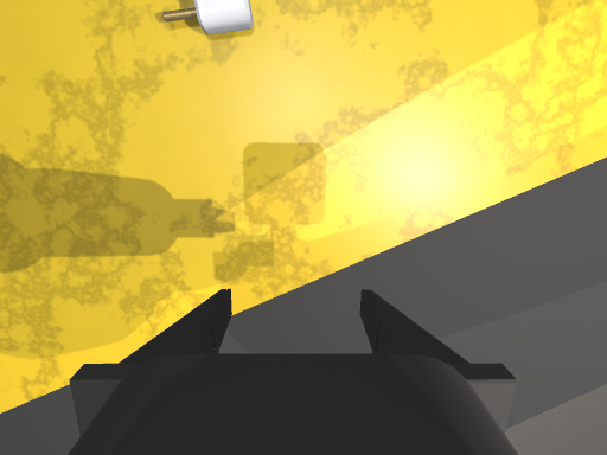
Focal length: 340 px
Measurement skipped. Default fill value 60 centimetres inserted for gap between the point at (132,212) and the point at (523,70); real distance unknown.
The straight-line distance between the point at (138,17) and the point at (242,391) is 20.5 centimetres.
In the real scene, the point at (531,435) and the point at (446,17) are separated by 155.6 centimetres, point to point.
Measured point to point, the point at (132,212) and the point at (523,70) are 24.6 centimetres apart.
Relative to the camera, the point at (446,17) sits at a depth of 18.7 centimetres.
